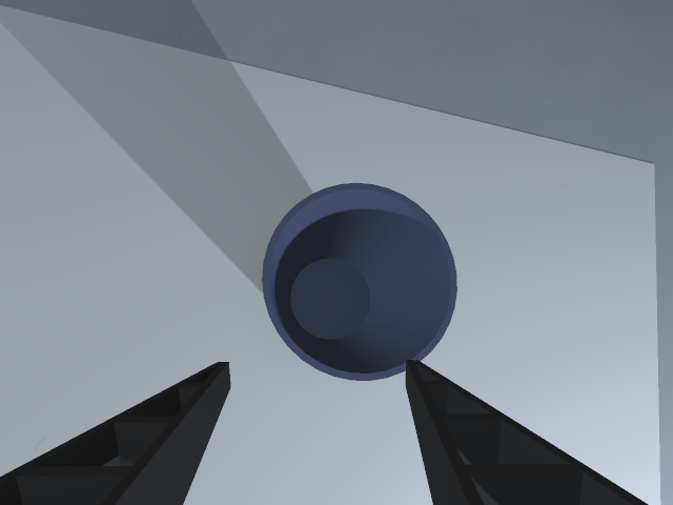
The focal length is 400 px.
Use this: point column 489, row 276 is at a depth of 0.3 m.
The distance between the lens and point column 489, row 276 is 0.3 m.
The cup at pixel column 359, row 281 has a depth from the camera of 0.28 m.
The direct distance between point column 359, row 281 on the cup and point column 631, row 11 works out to 0.372 m.
